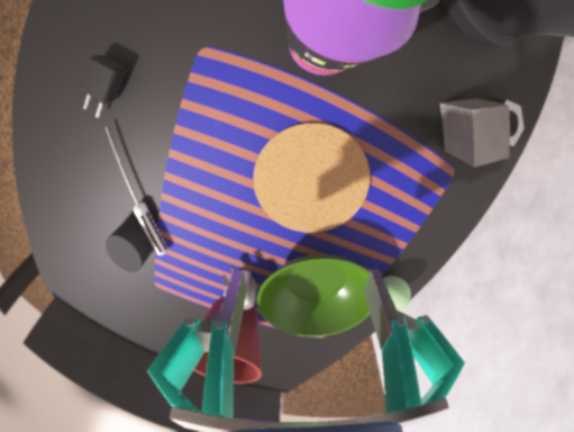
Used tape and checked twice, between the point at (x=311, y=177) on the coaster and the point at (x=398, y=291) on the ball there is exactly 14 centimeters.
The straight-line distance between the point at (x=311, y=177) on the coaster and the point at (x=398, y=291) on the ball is 14 centimeters.
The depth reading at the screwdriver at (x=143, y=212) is 20 centimeters.
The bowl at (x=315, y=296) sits 25 centimeters from the camera.
